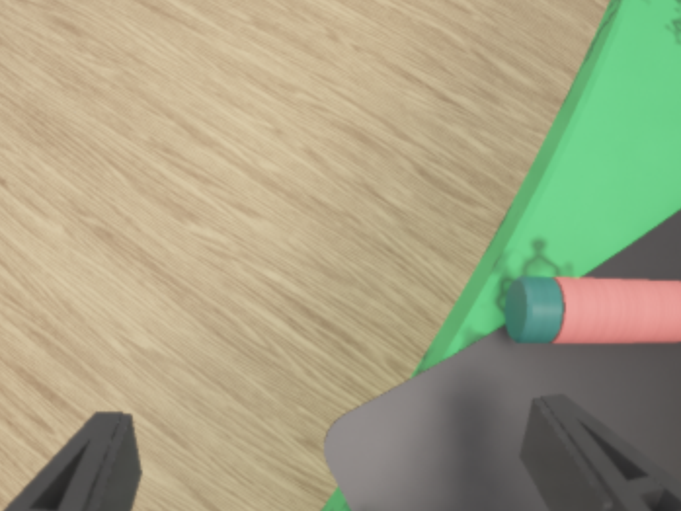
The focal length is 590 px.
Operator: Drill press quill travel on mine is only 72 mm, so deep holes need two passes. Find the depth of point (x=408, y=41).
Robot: It's 1007 mm away.
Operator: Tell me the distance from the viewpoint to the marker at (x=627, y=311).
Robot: Somewhere near 131 mm.
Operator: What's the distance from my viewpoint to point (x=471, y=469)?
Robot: Maybe 135 mm.
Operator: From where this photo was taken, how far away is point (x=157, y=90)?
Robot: Estimated at 937 mm.
